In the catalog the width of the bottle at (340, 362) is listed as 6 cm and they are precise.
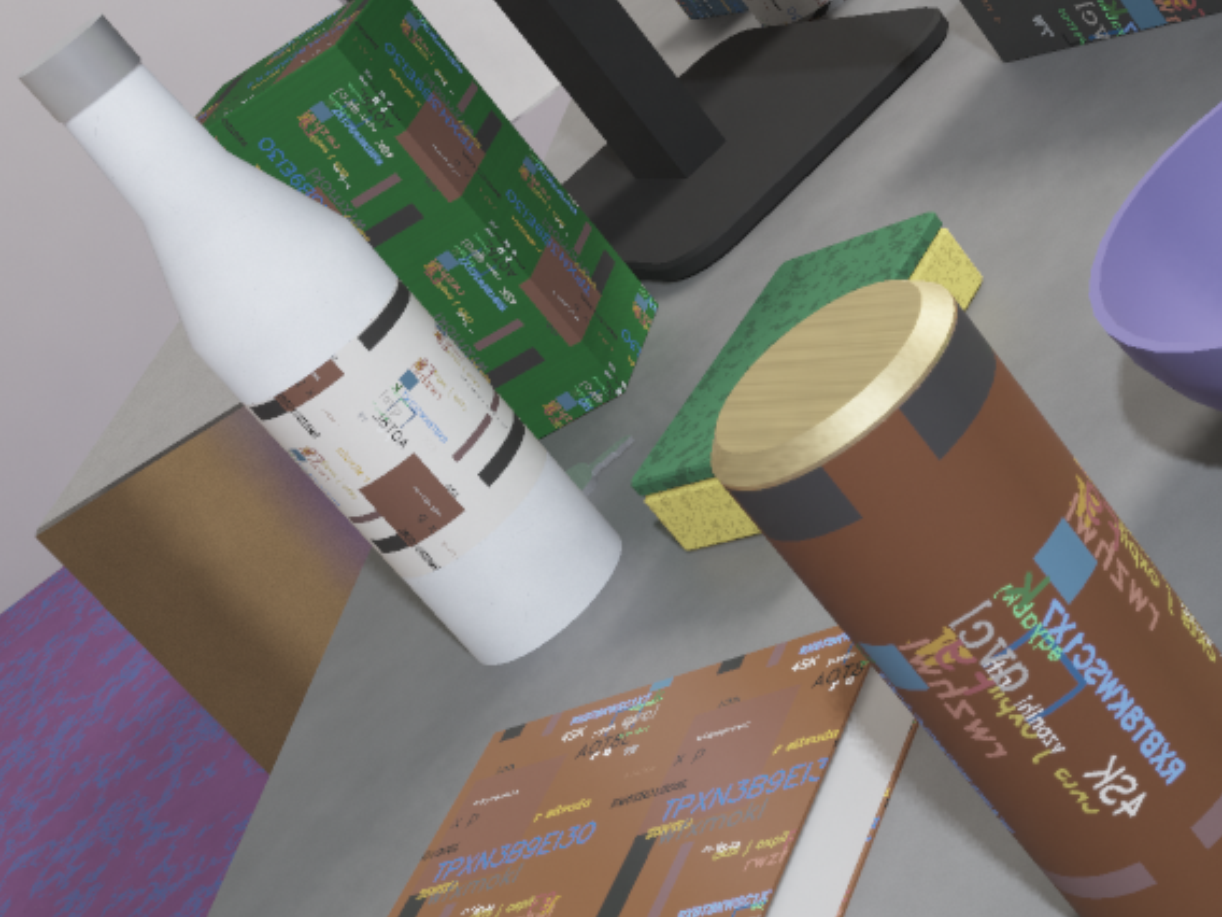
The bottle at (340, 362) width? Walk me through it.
Physical size ~ 6.0 cm, as given
No estimate is needed, so the answer is 6.0 cm.
